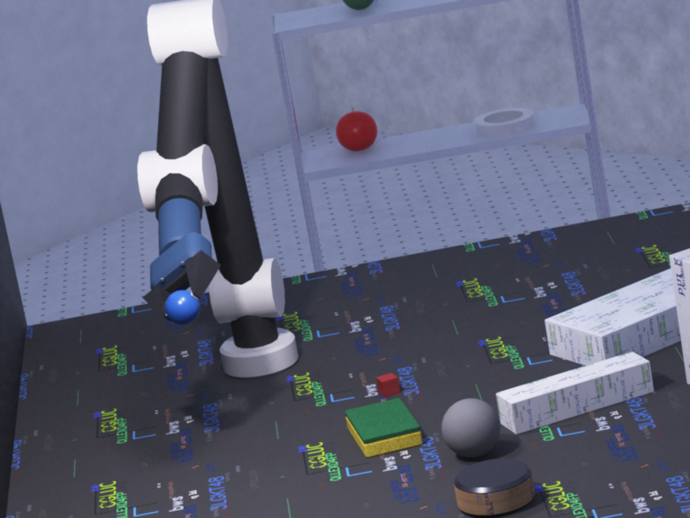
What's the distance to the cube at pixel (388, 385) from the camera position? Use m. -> 3.34 meters
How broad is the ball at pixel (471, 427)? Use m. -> 0.07 meters
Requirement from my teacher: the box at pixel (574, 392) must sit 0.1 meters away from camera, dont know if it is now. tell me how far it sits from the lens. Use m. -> 3.17 meters
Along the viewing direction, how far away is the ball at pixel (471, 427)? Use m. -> 3.07 meters
